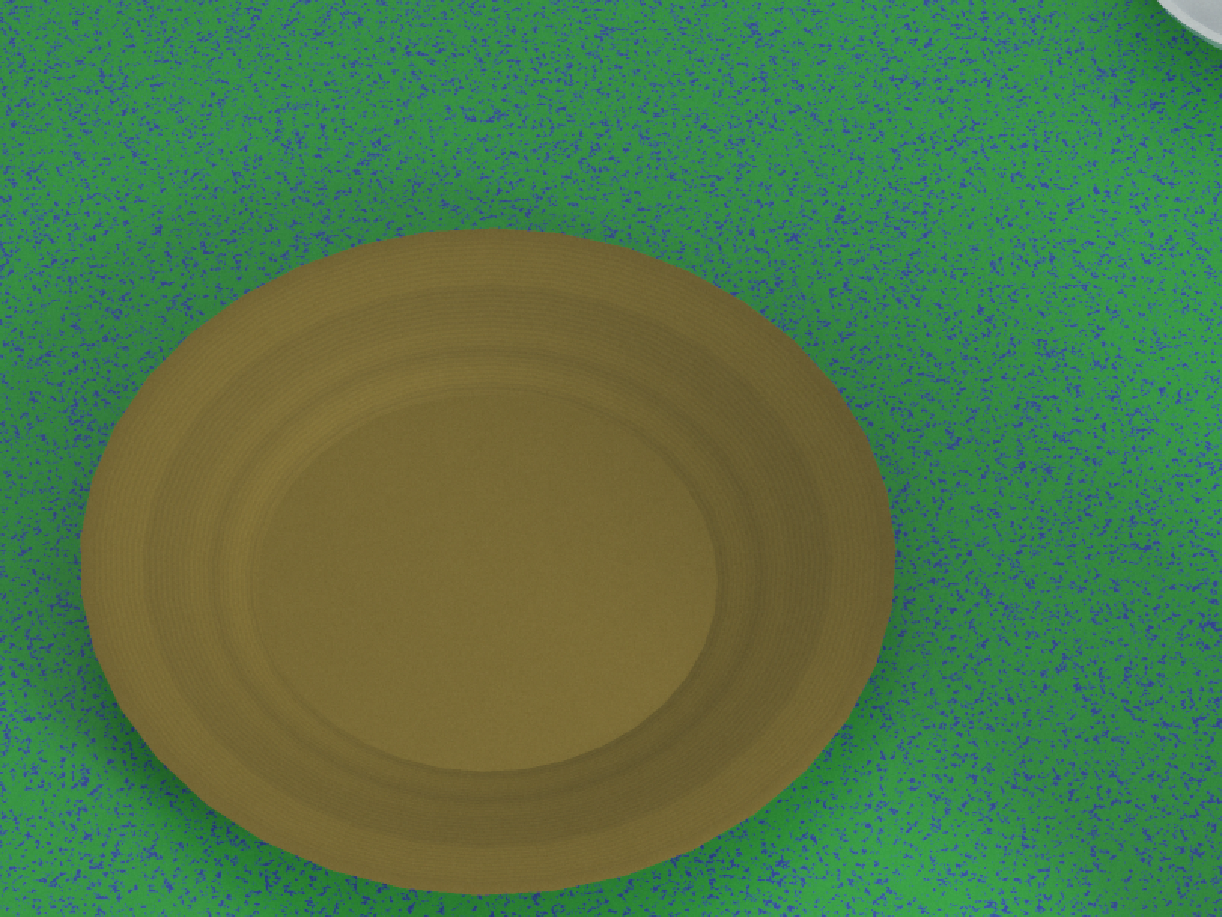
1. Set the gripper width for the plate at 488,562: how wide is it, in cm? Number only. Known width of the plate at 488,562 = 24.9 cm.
24.9
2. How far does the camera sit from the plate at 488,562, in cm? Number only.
136.7
